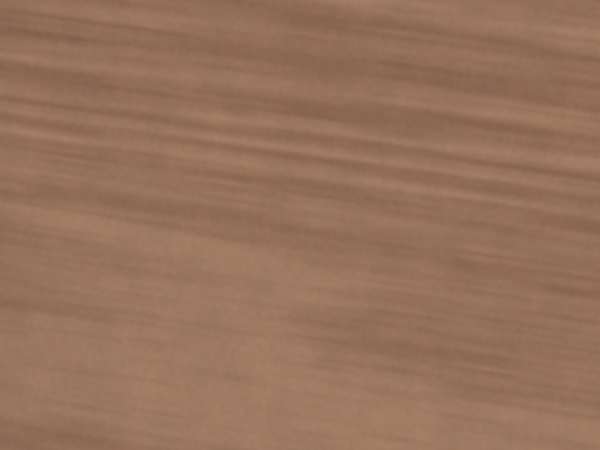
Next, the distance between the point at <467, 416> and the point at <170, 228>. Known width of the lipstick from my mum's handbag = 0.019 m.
around 0.081 m
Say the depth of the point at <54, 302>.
around 0.868 m
